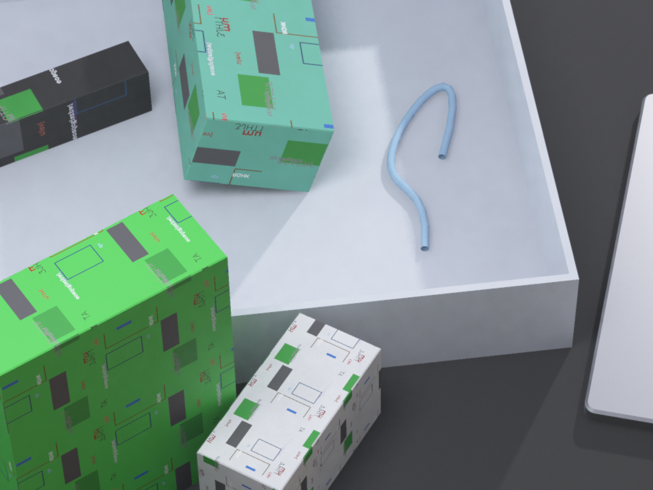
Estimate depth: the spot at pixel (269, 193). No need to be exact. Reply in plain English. Roughly 186 cm.
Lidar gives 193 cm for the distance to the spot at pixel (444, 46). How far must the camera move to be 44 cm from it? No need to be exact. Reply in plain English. Going by the figure you gave, it's 149 cm.
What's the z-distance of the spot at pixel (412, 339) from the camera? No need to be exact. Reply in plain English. The depth is 172 cm.
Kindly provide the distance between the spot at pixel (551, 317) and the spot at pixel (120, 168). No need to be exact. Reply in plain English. 35 cm
